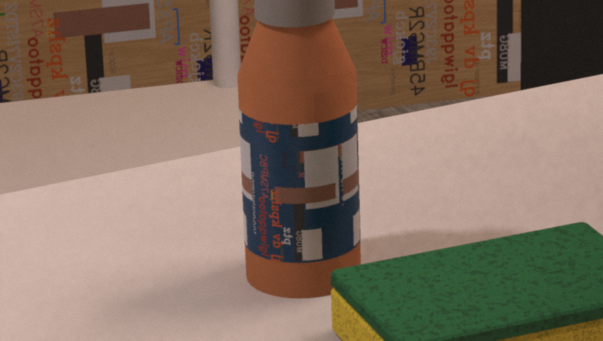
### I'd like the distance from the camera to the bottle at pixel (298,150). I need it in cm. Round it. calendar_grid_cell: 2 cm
91 cm

